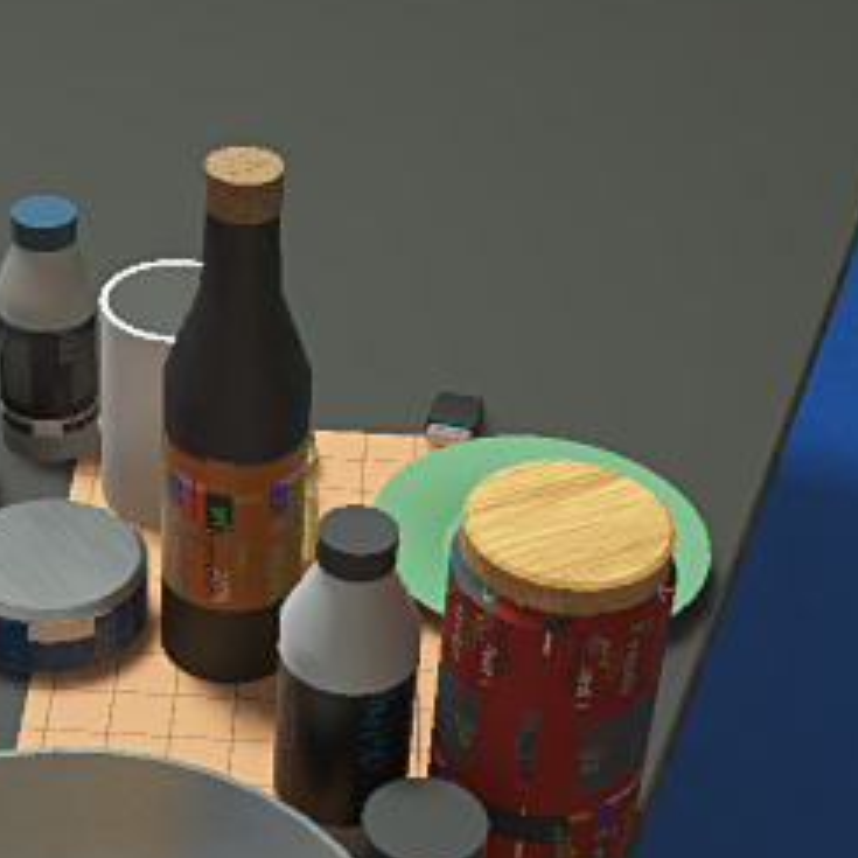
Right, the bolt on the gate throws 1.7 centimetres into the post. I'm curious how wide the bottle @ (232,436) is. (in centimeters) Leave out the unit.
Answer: 5.8
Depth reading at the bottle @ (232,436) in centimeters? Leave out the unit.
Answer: 86.7
